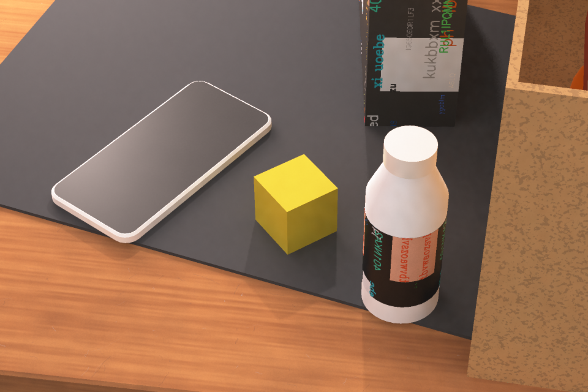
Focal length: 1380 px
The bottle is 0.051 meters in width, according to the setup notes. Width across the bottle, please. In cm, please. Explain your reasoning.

Actual size = 5.1 cm (from the question)
No estimate is needed, so the answer is 5.1 cm.
